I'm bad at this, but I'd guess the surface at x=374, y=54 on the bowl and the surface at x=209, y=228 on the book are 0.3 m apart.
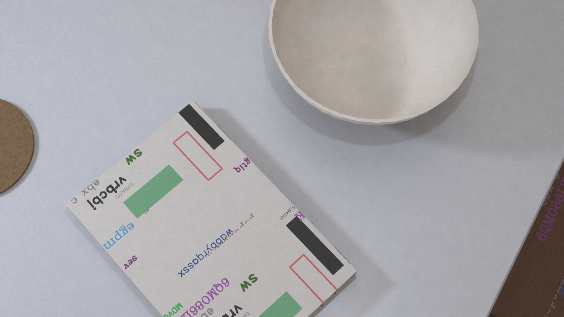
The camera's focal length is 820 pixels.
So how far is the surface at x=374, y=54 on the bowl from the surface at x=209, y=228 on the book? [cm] 23.2 cm.
